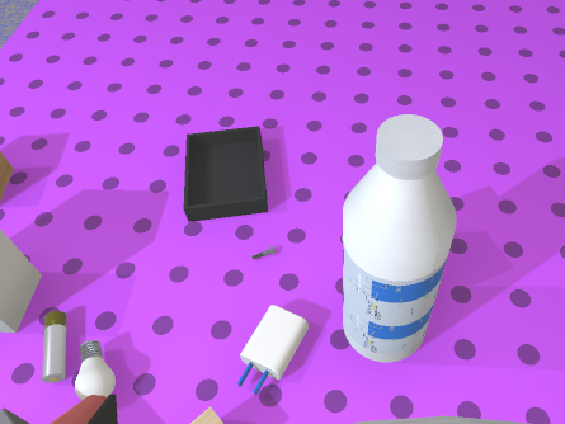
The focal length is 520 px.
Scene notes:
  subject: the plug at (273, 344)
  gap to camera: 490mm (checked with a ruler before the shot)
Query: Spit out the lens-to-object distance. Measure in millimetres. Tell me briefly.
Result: The camera is separated from the plug at (273, 344) by 490mm.
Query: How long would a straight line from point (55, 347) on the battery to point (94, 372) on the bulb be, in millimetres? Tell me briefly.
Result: The distance from point (55, 347) on the battery to point (94, 372) on the bulb is 62mm.
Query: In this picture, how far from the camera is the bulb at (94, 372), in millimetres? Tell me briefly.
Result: Seen from the camera, the bulb at (94, 372) lies at a depth of 483mm.
